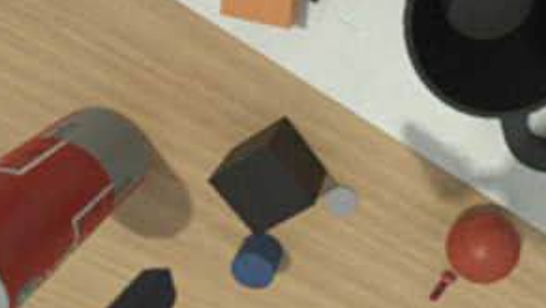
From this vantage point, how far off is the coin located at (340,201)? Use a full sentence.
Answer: Seen from the camera, the coin located at (340,201) lies at a depth of 334 mm.
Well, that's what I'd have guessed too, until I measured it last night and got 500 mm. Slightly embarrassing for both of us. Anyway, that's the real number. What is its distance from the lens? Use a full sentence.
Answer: The range from the camera to the coin located at (340,201) is 500 mm.
